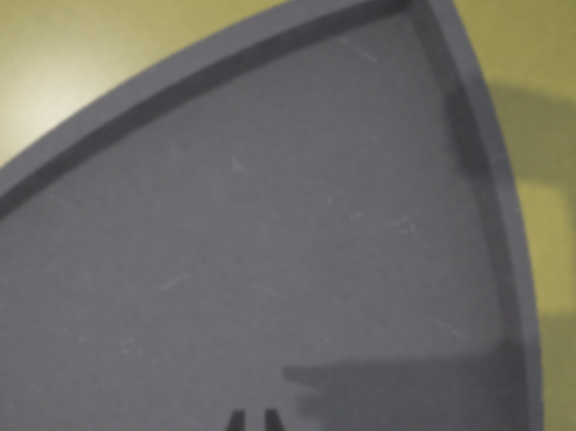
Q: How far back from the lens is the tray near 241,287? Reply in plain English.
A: The tray near 241,287 sits 13.6 centimetres from the camera.
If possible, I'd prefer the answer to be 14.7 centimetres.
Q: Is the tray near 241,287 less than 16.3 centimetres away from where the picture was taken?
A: Yes.
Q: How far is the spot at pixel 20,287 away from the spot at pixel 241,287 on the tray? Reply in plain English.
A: The segment joining the spot at pixel 241,287 on the tray and the spot at pixel 20,287 has a length of 8.2 centimetres.
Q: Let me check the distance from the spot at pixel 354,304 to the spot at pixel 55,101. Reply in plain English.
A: The direct distance between the spot at pixel 354,304 and the spot at pixel 55,101 works out to 12.1 centimetres.
